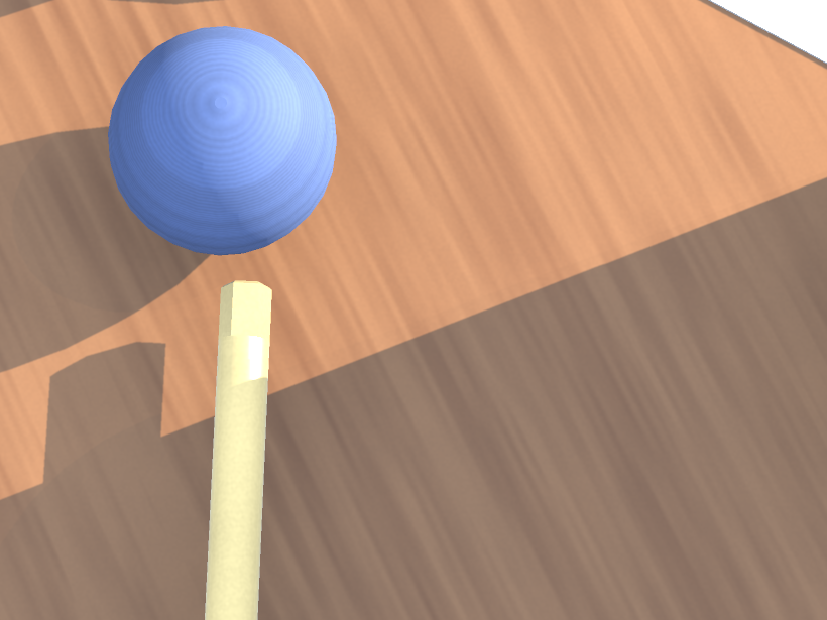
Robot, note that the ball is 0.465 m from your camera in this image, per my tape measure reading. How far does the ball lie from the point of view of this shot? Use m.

0.465 m

